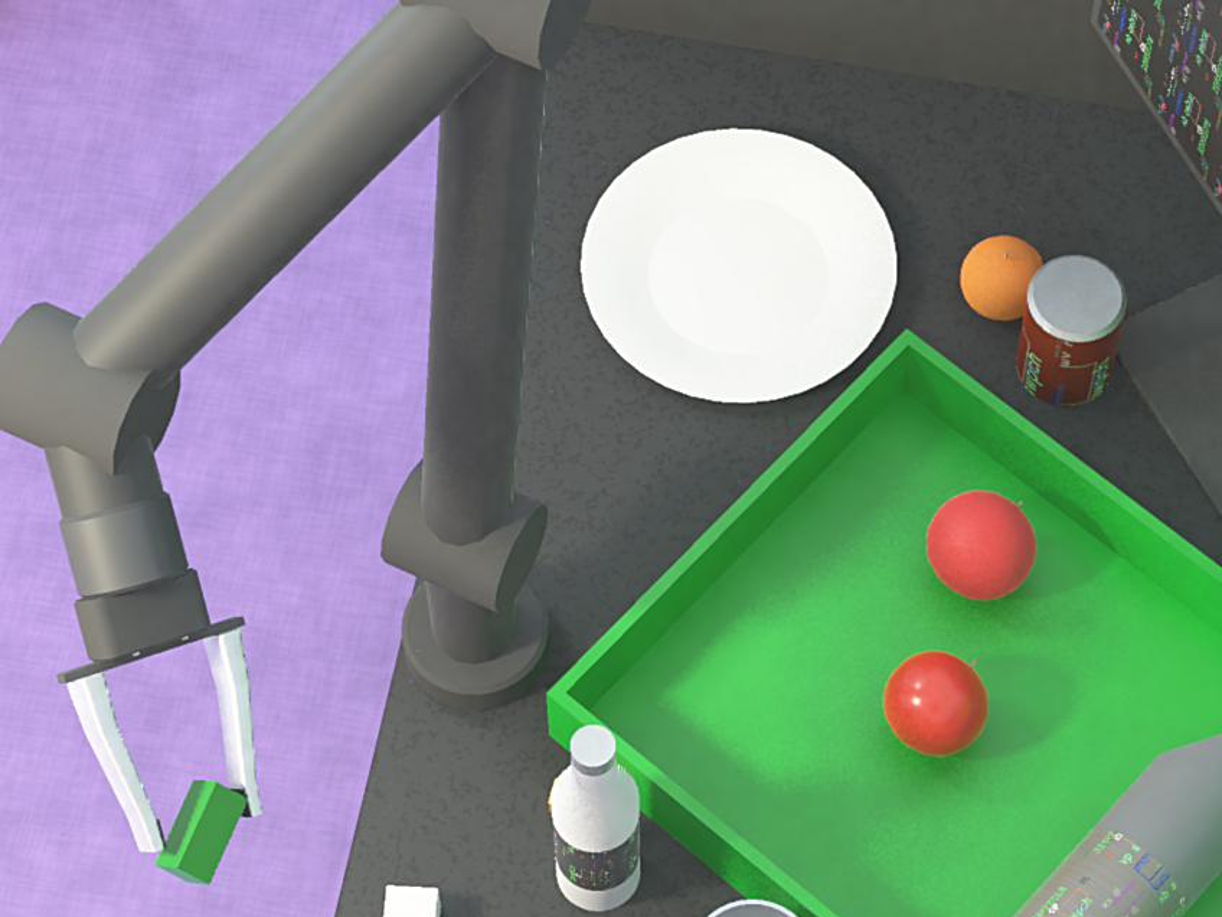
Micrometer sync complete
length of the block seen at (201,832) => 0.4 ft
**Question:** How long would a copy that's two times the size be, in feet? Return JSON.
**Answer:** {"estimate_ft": 0.8}

